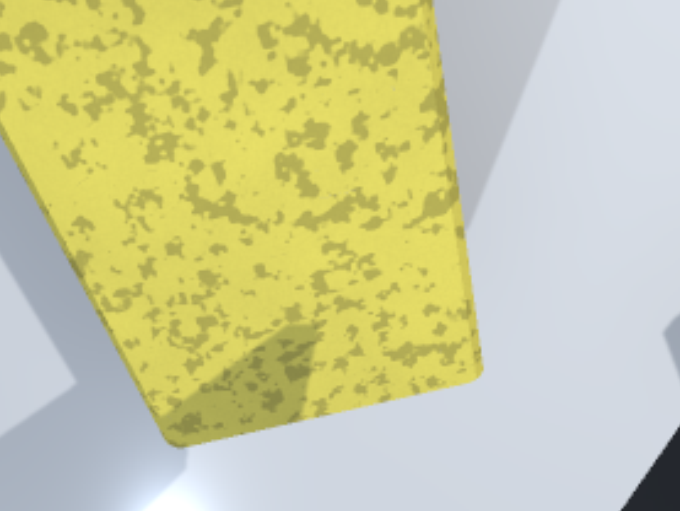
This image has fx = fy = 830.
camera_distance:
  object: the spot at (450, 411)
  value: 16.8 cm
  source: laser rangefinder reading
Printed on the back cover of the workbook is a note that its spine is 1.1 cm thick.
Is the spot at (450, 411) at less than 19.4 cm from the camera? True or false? true
